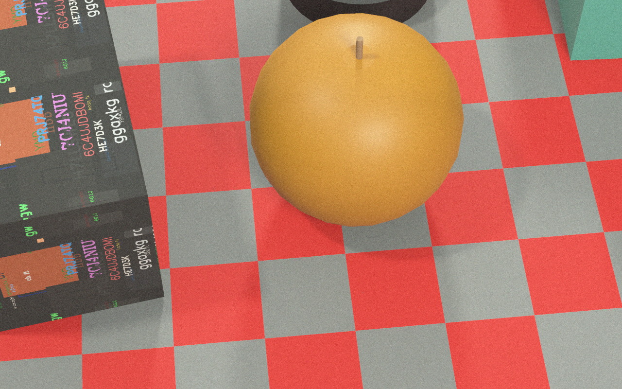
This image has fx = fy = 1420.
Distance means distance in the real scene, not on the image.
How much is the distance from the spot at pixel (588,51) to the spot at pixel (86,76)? 22.2 centimeters.
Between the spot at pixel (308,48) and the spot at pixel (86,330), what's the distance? 13.6 centimeters.
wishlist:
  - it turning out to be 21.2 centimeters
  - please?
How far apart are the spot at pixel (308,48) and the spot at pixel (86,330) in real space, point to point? 13.6 centimeters.
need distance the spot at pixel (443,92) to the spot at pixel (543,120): 8.7 centimeters.
